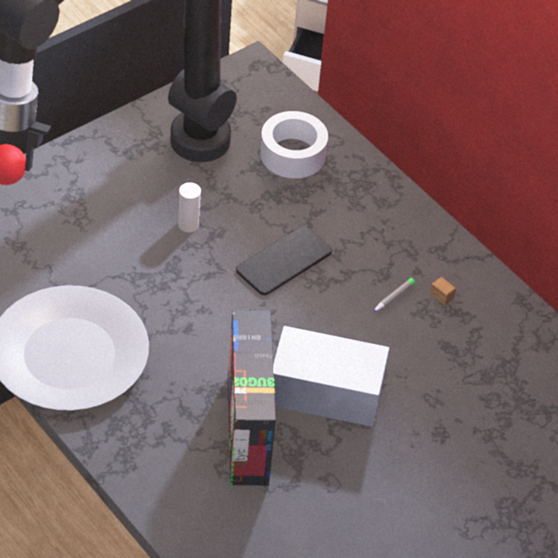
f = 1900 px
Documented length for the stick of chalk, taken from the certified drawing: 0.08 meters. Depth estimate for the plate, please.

2.91 meters

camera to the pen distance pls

2.99 meters

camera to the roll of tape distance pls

3.13 meters

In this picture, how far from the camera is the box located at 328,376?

2.79 meters

